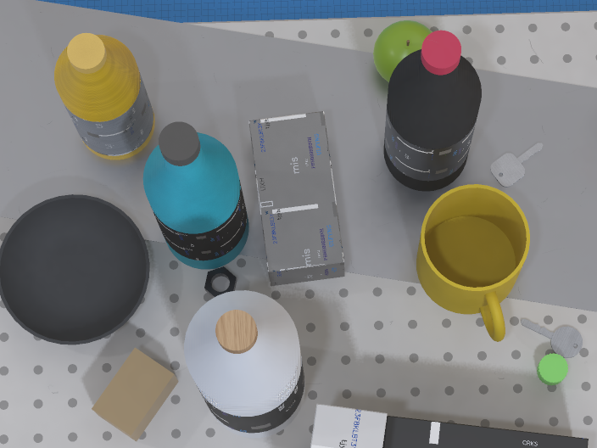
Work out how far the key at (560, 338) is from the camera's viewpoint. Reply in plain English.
Along the camera's viewing axis, the key at (560, 338) is 1.74 meters out.
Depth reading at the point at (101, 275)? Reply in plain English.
The distance from the camera to the point at (101, 275) is 1.76 meters.
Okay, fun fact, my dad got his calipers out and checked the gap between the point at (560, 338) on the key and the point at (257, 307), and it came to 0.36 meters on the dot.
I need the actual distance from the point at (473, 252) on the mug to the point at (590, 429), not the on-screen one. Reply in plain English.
The direct distance between the point at (473, 252) on the mug and the point at (590, 429) works out to 0.18 meters.
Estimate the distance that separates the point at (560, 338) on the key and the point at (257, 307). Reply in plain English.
As the crow flies, the point at (560, 338) on the key to the point at (257, 307) is 0.36 meters.
